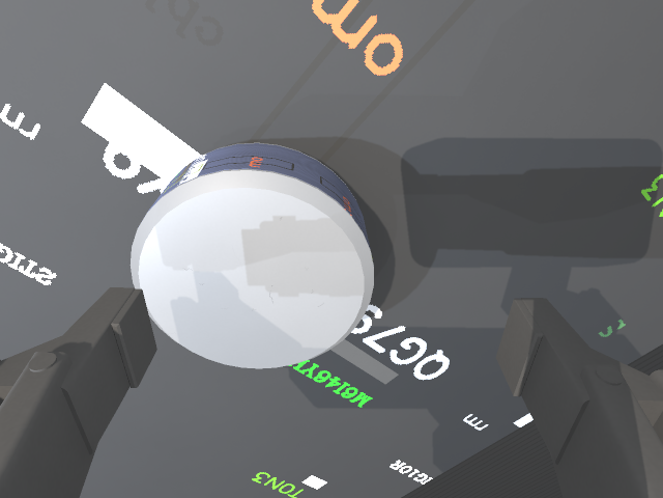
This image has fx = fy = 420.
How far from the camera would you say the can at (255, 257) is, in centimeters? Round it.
Approx. 14 centimetres
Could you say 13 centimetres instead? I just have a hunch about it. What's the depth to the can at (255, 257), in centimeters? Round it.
Approx. 14 centimetres
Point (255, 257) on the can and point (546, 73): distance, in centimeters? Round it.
Approx. 12 centimetres
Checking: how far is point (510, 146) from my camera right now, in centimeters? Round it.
Approx. 16 centimetres
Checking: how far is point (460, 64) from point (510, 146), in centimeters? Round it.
Approx. 4 centimetres
